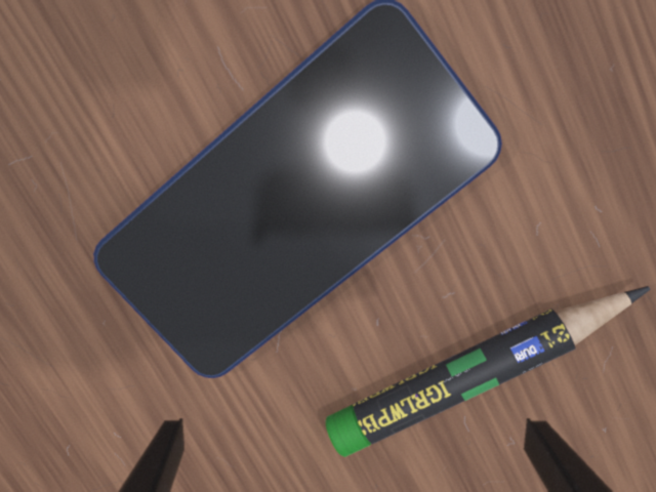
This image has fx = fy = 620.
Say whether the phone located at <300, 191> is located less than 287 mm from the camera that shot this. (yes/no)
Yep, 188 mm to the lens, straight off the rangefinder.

Yes.

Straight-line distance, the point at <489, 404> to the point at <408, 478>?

40 mm.

